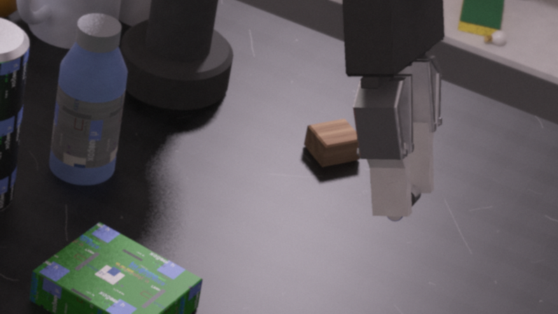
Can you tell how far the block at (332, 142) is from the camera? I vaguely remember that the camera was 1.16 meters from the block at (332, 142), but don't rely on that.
1.41 meters

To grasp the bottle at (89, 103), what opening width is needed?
0.05 meters

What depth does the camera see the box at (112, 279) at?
1.22 meters

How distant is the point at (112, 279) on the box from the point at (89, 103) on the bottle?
0.14 meters

